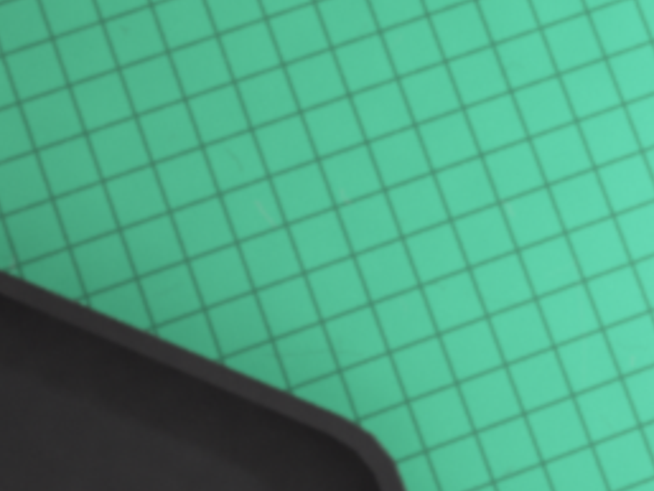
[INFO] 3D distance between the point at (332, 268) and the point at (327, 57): 8.1 centimeters
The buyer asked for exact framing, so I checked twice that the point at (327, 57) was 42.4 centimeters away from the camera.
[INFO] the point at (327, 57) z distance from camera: 42.4 centimeters
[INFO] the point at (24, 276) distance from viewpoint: 42.1 centimeters
